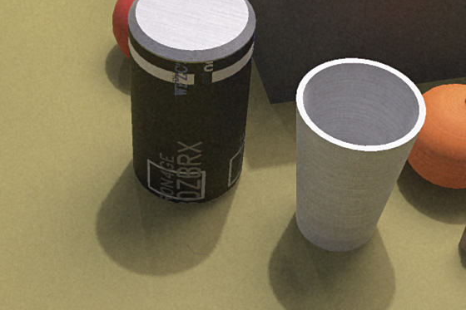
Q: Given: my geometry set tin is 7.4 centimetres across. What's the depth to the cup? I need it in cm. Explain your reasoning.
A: True span ≈ 5.8 cm
Edge pixels: (296, 155), (408, 155)
Span in pixels = 408 − 296 = 112 px
Focal length ≈ 930 px
Distance = focal length × true span / span in pixels = 930 × 5.8 / 112 = 48.2 cm
